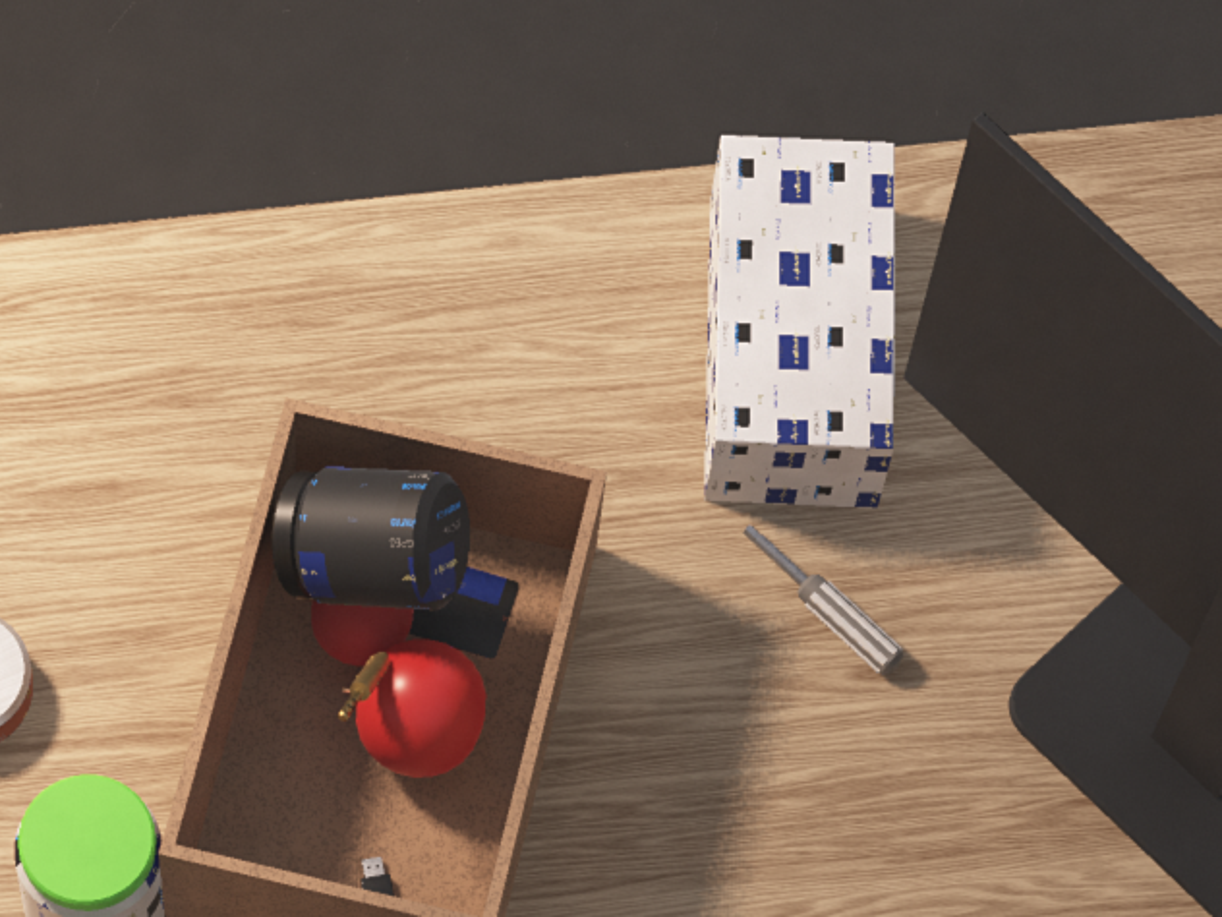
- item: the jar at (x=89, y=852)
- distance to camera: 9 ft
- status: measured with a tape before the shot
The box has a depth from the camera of 10 ft.
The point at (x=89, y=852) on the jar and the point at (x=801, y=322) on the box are 2 ft apart.
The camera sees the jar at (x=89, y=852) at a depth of 9 ft.
